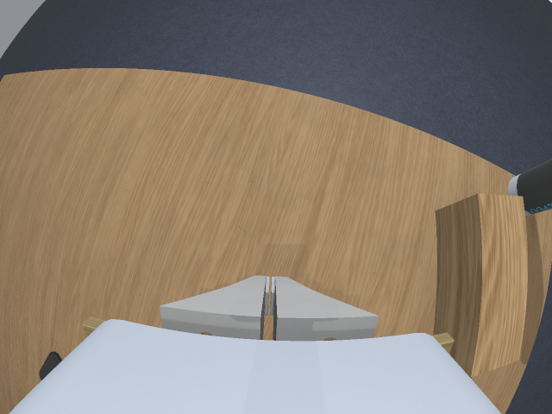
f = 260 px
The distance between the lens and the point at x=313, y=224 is 21.3 cm.
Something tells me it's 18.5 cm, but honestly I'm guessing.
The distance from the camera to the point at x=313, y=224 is 21.3 cm.
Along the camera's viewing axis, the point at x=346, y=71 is 106.9 cm out.
